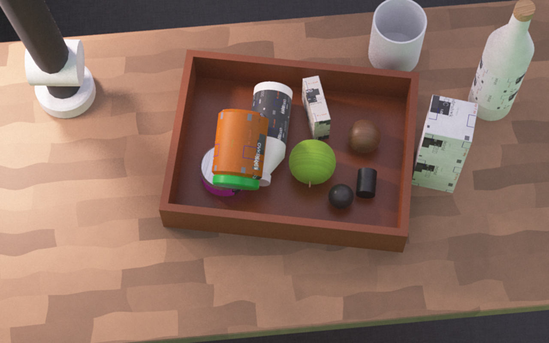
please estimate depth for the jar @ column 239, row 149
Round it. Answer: 1.7m
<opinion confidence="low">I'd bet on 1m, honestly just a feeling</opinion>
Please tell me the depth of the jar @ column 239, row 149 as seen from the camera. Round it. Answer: 1.7m
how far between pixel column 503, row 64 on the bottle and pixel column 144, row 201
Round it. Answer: 0.6m
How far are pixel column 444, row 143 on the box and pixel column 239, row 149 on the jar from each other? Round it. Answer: 0.3m
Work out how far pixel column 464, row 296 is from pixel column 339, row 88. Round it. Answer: 0.4m
